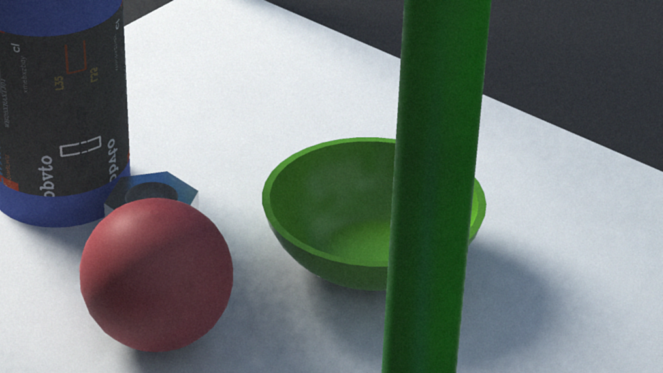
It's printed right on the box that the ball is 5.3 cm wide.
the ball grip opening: 5.3 cm
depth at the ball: 60.5 cm
